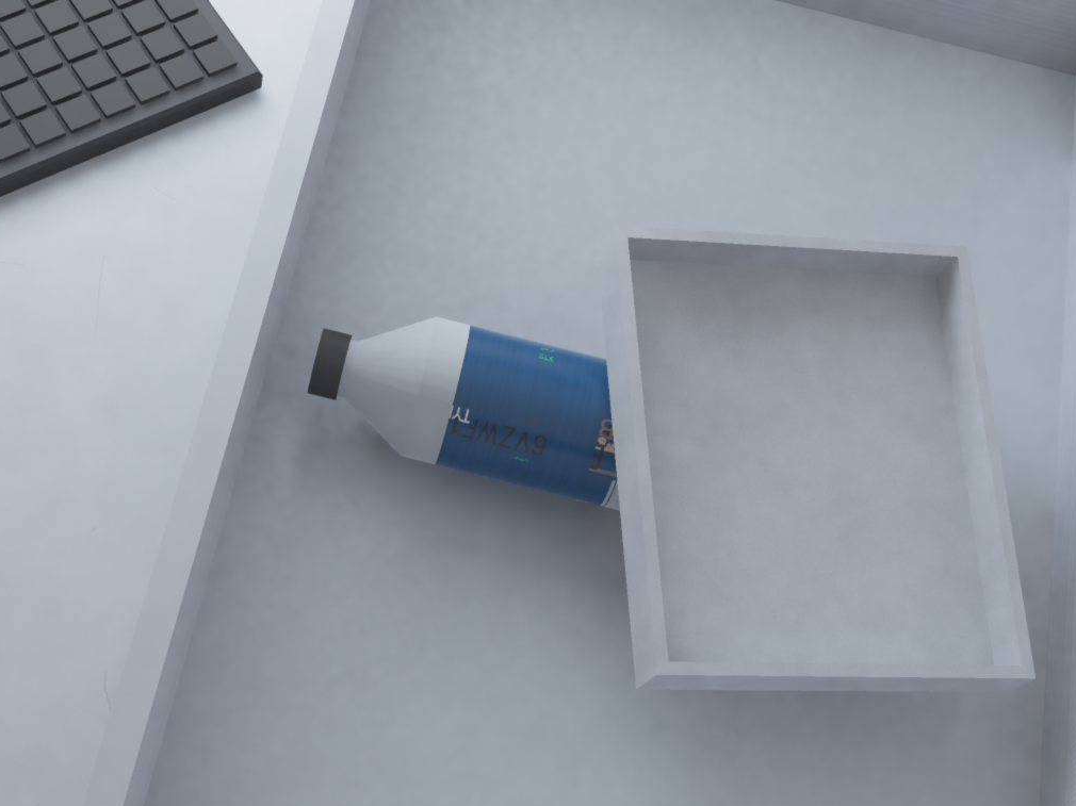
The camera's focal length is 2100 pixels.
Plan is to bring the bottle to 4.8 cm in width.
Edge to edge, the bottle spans 6.2 cm.
